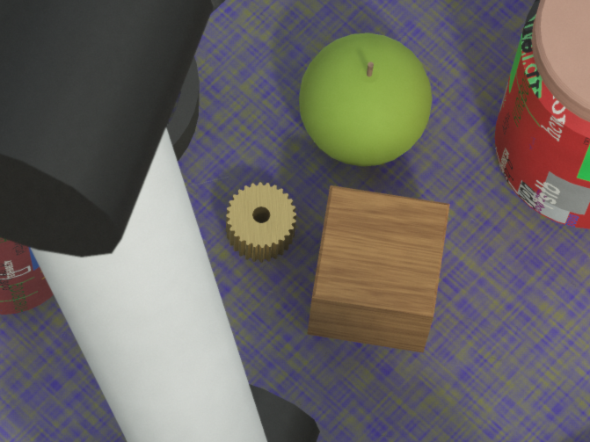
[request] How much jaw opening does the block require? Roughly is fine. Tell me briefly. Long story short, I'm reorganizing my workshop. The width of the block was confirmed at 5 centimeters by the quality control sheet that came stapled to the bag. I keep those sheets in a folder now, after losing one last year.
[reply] 5 centimeters
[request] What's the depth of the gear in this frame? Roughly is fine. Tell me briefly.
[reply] Depth: 102 centimeters.
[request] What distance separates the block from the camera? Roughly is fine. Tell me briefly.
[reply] 97 centimeters.
